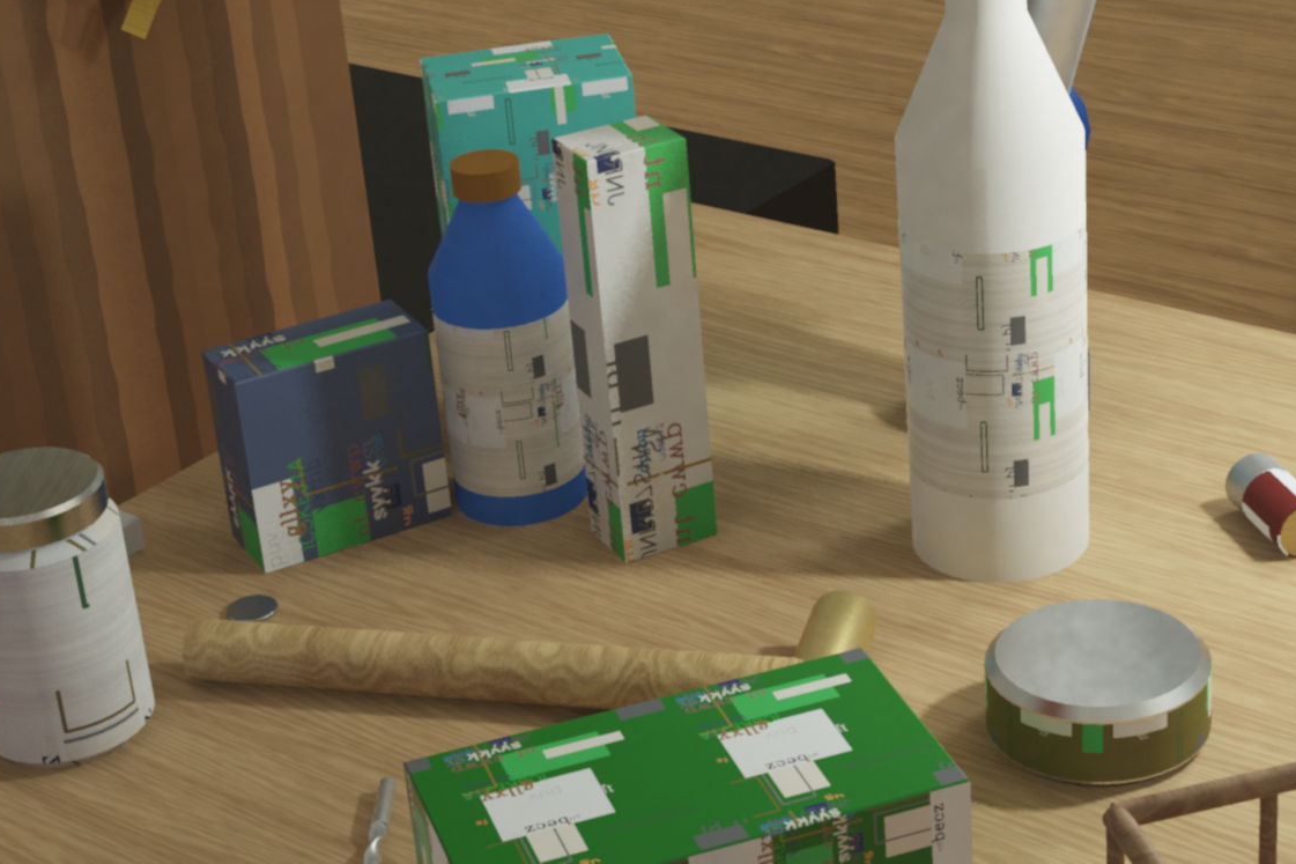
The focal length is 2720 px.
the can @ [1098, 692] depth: 1m
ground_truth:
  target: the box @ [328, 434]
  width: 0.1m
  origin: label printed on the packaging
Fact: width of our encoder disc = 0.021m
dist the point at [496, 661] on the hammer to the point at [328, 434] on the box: 0.17m
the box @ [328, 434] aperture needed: 0.1m
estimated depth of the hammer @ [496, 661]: 1.09m
